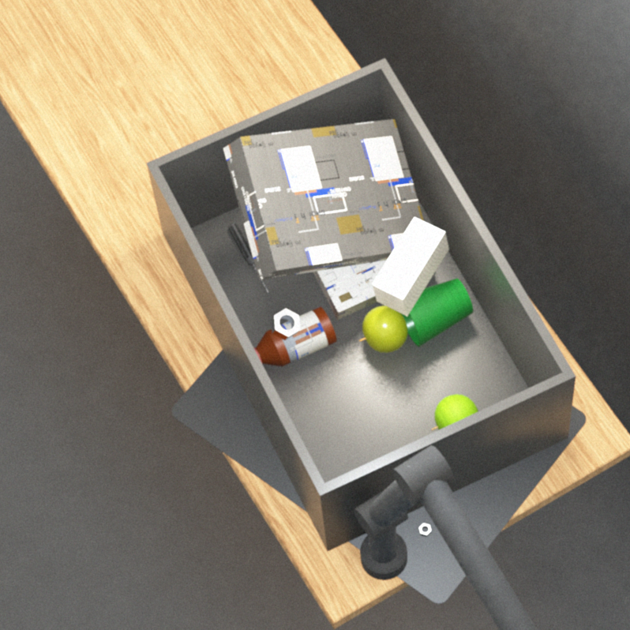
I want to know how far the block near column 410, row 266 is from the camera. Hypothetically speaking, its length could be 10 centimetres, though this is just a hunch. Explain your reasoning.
Actual size ≈ 13.7 cm
Edges: (386, 306), (435, 227)
Apparent size = sqrt((435 - 386)^2 + (306 - 227)^2) = 93 px
Focal length ≈ 2200 px
Depth = focal length * actual size / apparent size = 2200 * 13.7 / 93 = 324.1 cm
